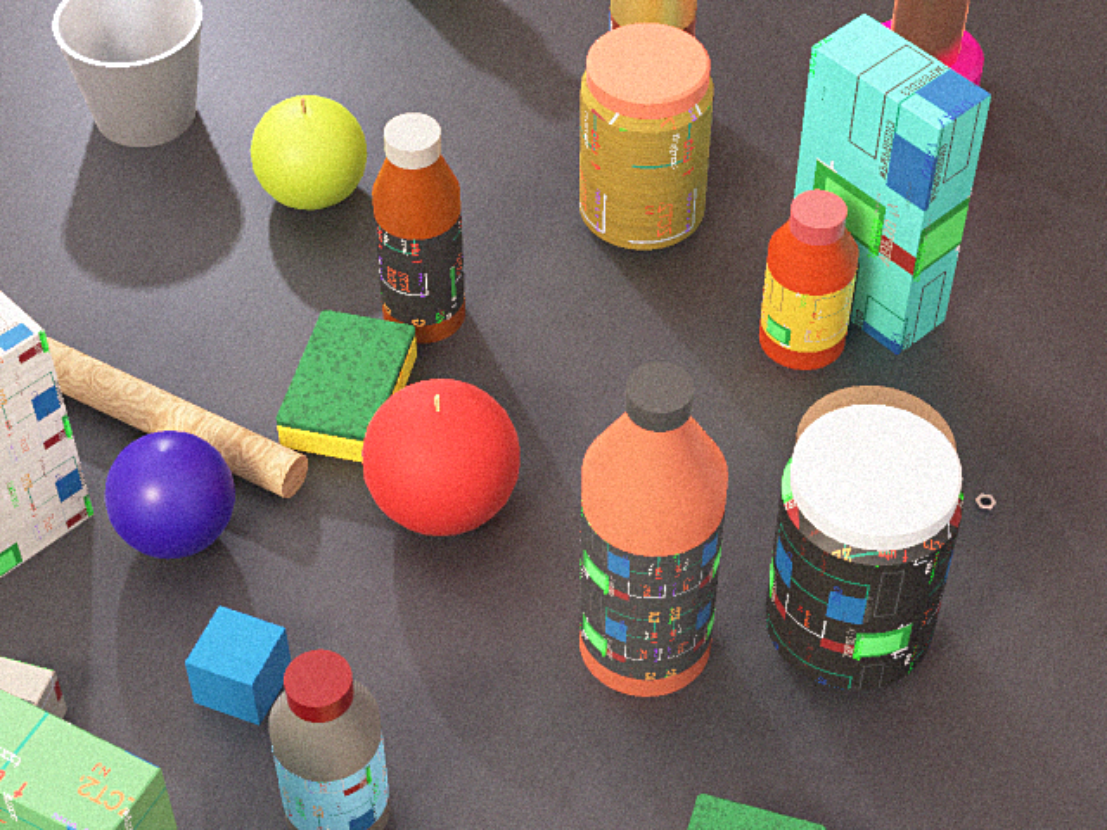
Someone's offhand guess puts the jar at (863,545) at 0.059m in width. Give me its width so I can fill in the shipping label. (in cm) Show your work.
Distance from the camera ~ 100.3 cm
Opposite edges: (775, 532), (949, 561)
Apparent span = sqrt((949 - 775)**2 + (561 - 532)**2) = 176 px
Focal length ~ 2110 px
Real span = distance from the camera * apparent span / focal length = 100.3 * 176 / 2110 = 8.4 cm
